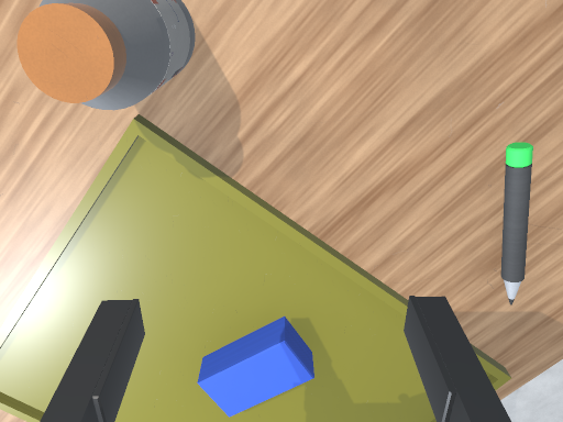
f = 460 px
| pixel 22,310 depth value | 29.4 centimetres |
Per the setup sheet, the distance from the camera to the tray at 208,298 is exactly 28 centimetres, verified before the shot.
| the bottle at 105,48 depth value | 13.4 centimetres |
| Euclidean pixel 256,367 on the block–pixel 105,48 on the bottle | 20 centimetres |
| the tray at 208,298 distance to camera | 28 centimetres |
